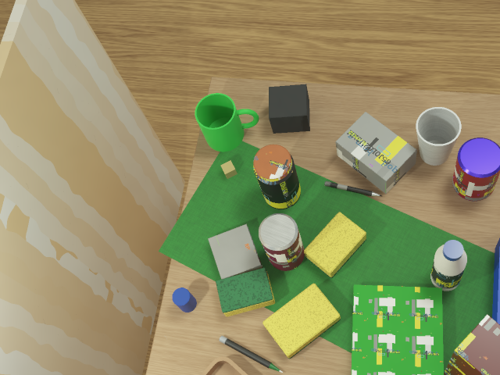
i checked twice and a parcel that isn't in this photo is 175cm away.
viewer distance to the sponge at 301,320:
122cm.
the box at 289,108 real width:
7cm.
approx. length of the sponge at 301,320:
11cm.
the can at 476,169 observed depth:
119cm.
